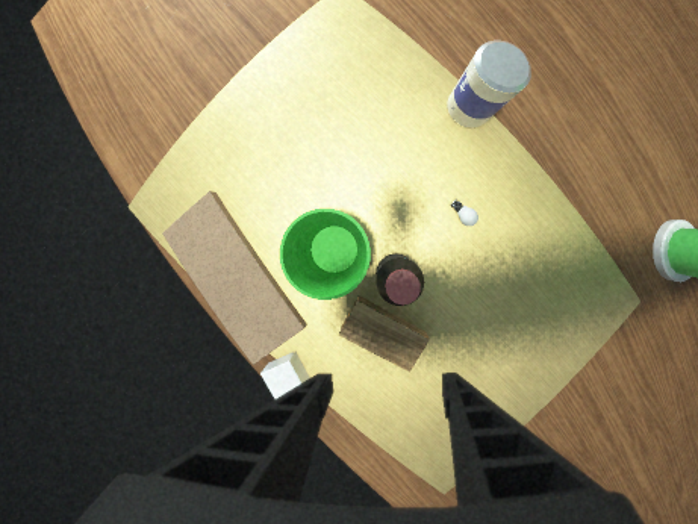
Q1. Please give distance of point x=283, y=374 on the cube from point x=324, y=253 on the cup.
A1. 14.5 cm.

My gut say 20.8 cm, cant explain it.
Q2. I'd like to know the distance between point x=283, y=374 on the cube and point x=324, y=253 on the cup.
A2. 14.5 cm.

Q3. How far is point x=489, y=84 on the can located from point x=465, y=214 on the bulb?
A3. 15.8 cm.

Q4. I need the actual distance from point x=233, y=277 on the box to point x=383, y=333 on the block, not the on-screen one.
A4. 18.2 cm.

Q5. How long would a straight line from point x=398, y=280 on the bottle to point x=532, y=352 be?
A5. 23.6 cm.

